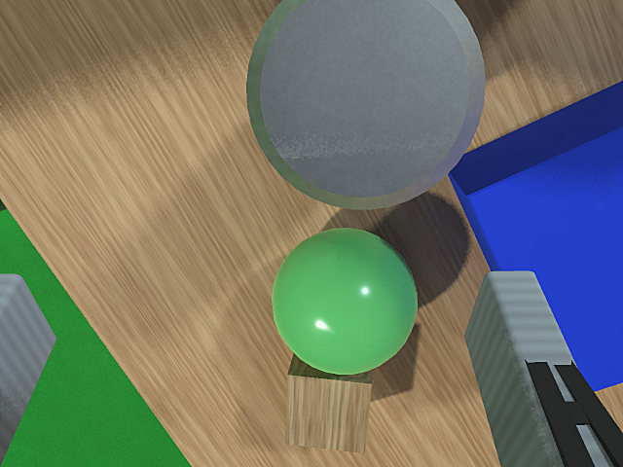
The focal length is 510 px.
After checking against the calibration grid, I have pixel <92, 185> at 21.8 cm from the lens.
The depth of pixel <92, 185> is 21.8 cm.
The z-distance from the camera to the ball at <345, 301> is 16.4 cm.
